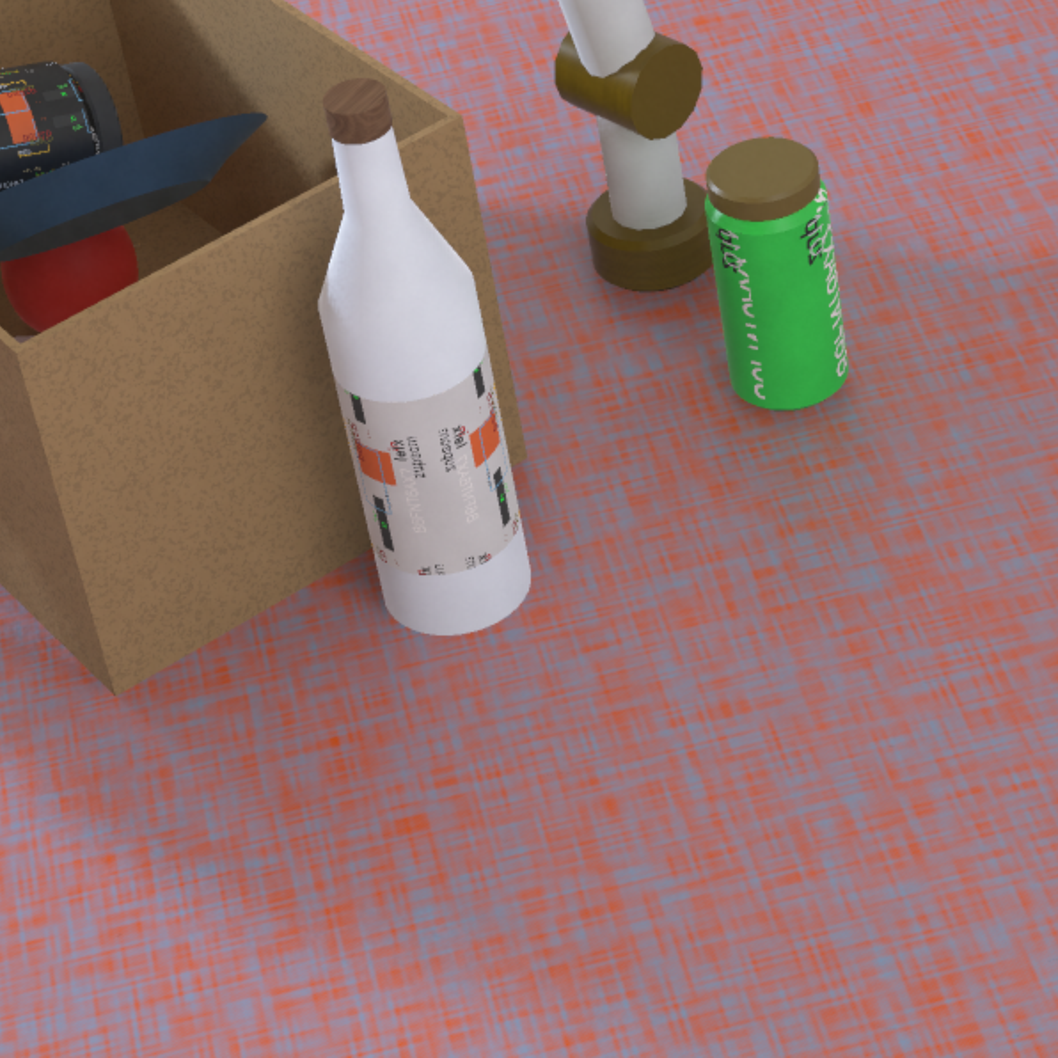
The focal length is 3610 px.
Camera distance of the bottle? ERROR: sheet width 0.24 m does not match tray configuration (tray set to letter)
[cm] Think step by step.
Actual size ~ 7.4 cm
Opposite edges: (334, 372), (485, 339)
Size in pixels = sqrt((485 - 334)**2 + (372 - 339)**2) = 155 px
Distance = focal length * actual size / size in pixels = 3610 * 7.4 / 155 = 172.3 cm
